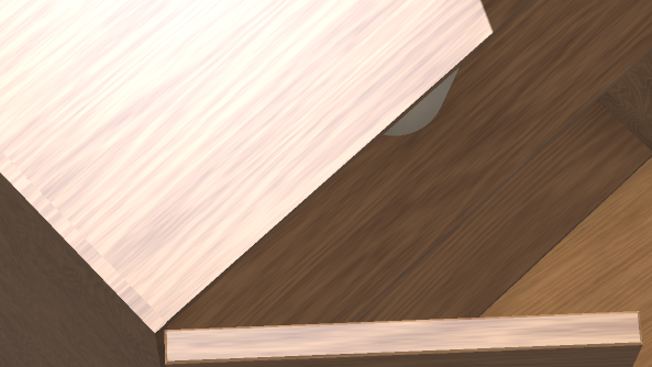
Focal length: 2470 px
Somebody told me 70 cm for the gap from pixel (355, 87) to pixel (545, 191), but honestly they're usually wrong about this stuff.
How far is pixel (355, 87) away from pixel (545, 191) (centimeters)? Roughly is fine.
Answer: 51
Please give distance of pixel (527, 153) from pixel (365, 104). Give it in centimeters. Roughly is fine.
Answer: 26
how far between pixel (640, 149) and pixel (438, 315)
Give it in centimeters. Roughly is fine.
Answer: 17
